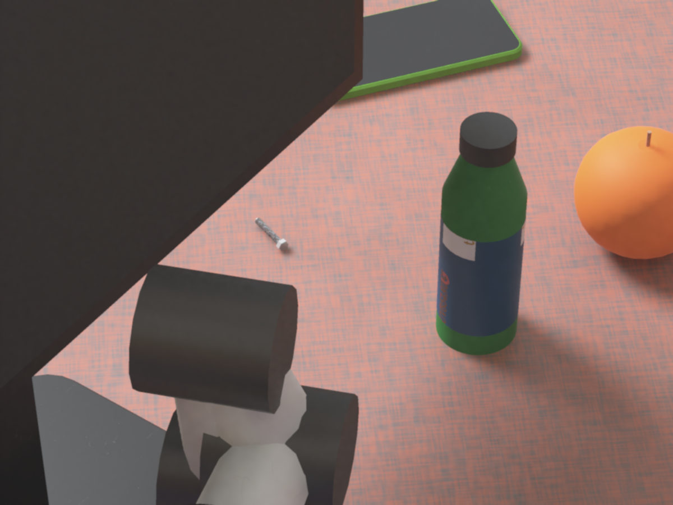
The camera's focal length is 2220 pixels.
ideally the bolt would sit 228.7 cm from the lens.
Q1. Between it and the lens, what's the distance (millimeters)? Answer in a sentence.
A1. I'd estimate 1304 millimetres.

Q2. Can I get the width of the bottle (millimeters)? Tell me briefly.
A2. Looks like 45 millimetres.

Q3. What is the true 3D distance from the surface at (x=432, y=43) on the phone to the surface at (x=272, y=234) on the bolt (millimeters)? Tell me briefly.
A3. Straight line: 203 millimetres.

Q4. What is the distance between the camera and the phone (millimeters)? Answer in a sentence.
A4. It's about 1430 millimetres away.

